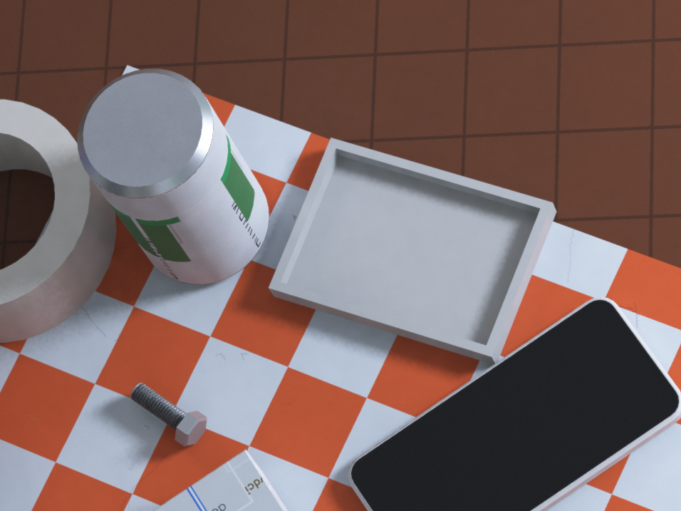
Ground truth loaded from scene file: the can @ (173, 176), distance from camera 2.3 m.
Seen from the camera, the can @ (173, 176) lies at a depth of 2.3 m.
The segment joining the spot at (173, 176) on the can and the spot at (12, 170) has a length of 0.25 m.
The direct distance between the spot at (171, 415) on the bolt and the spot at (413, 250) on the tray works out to 0.2 m.
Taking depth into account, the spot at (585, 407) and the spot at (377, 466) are 0.14 m apart.
